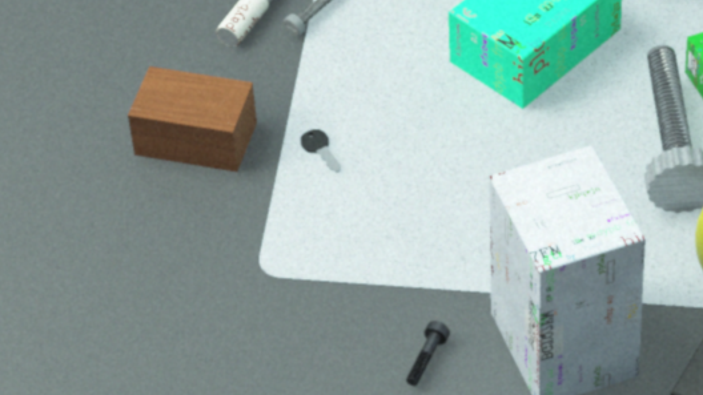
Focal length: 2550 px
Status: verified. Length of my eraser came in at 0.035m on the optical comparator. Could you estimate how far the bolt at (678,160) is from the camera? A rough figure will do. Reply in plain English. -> It's 1.6m away.
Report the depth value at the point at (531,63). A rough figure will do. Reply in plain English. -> Estimated at 1.7m.
